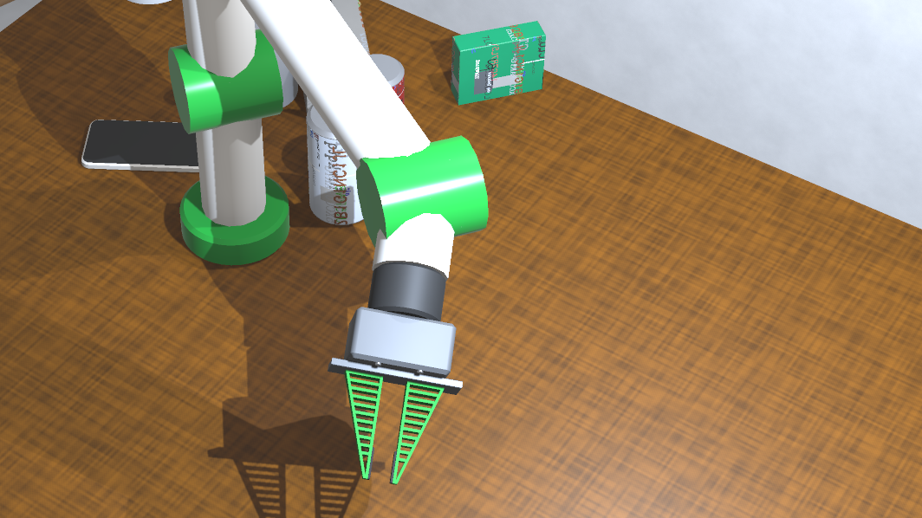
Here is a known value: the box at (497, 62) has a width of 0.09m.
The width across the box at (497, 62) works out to 0.09m.
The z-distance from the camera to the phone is 1.82m.
